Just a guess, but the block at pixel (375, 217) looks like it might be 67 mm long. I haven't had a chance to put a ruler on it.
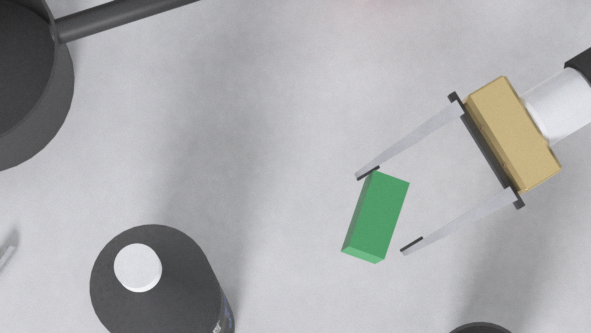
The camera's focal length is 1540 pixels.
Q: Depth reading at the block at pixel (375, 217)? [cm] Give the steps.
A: Real span ≈ 7.0 cm
Edges: (361, 259), (389, 175)
Span in pixels = √((389 − 361)² + (259 − 175)²) = 89 px
Depth = focal length × real span / span in pixels = 1540 × 7.0 / 89 = 121.1 cm
